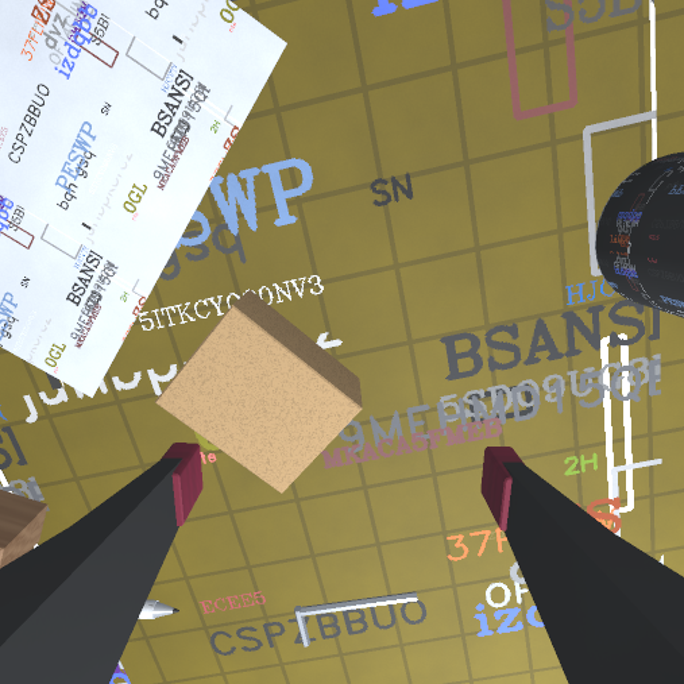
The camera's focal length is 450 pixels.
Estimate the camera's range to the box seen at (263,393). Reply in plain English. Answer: The distance from the camera to the box seen at (263,393) is 21.1 centimeters.
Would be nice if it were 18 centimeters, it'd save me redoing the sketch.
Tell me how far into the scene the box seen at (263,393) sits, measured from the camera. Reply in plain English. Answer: In camera coordinates, the box seen at (263,393) has a depth of 21.1 centimeters.
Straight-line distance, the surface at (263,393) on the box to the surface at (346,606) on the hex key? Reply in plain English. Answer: The Euclidean distance from the surface at (263,393) on the box to the surface at (346,606) on the hex key measures 17.3 centimeters.
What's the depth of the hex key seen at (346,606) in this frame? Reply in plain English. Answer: The depth of the hex key seen at (346,606) is 29.2 centimeters.
